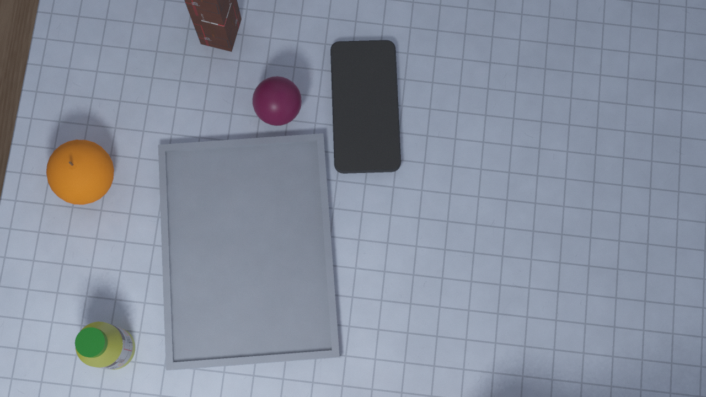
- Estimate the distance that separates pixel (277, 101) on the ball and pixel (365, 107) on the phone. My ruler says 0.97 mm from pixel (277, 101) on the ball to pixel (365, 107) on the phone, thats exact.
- It looks closer to 111 mm, so I'd double-check that 0.97 mm.
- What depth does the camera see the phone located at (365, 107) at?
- 1123 mm
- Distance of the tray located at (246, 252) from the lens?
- 1090 mm
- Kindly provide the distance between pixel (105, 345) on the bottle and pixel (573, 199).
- 546 mm
